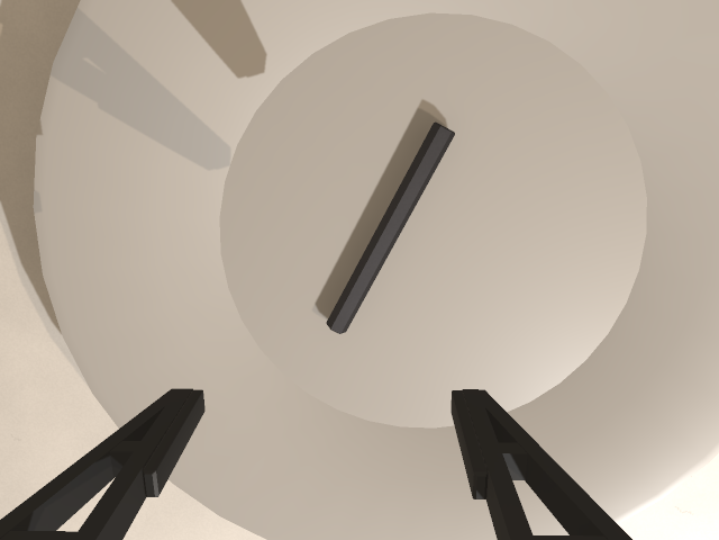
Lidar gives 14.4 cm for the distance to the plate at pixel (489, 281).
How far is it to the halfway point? It works out to 7.2 cm.
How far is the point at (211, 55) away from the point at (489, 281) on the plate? Straight line: 8.3 cm.
